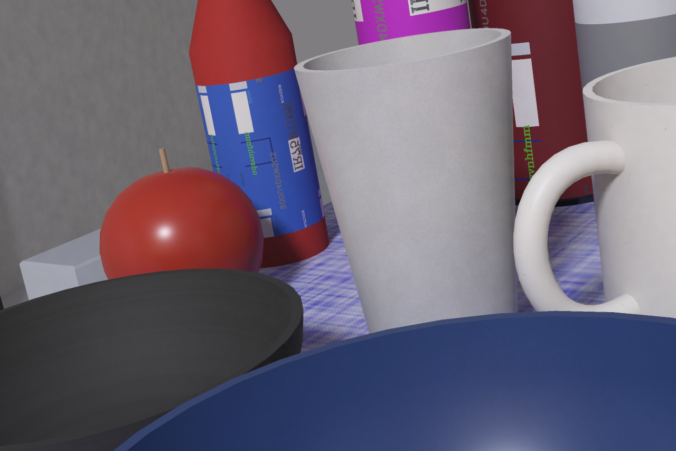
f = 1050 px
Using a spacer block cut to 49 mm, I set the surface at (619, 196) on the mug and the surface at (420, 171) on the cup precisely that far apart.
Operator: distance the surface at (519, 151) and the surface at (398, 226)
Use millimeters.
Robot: 165
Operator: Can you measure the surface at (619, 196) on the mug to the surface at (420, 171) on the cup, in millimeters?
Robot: 49
